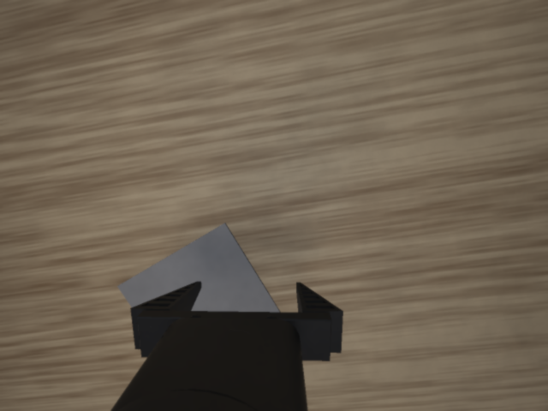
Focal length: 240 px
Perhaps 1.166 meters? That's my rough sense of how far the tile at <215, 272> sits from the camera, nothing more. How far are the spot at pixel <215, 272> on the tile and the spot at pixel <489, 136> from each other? 0.219 meters
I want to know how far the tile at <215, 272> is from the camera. 0.186 meters
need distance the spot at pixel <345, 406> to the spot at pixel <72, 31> 0.359 meters
